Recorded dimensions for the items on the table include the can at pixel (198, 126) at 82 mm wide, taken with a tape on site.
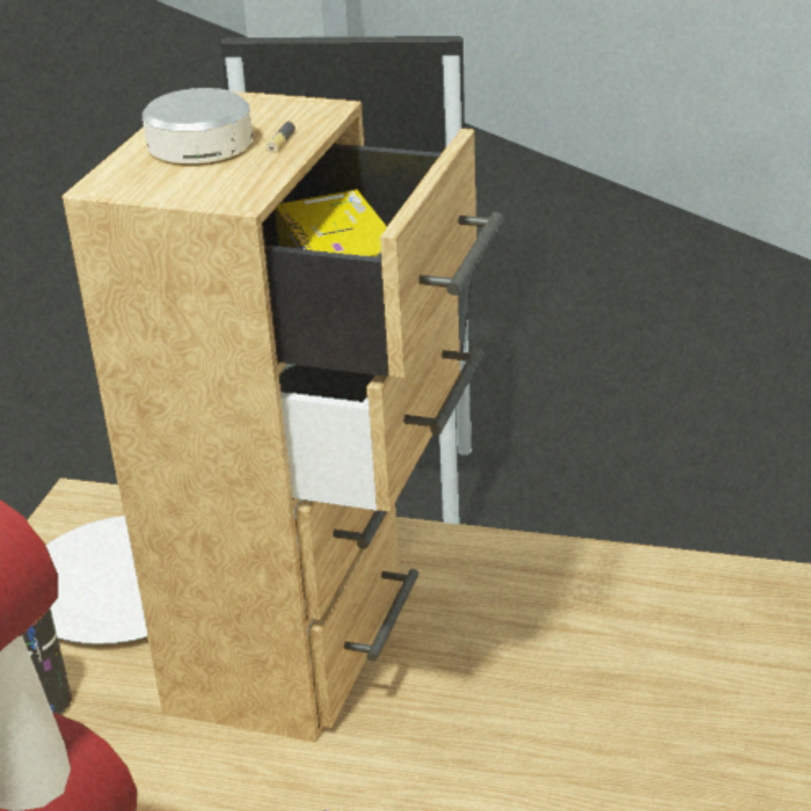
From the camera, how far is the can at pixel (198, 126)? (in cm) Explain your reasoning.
Physical span: about 8.2 cm (from the question)
Opposite edges: (146, 134), (250, 119)
Span in the image = sqrt((250 - 146)^2 + (134 - 119)^2) = 105 px
Focal length: about 1530 px
Distance from the camera = focal length * physical span / span in the image = 1530 * 8.2 / 105 = 119.5 cm
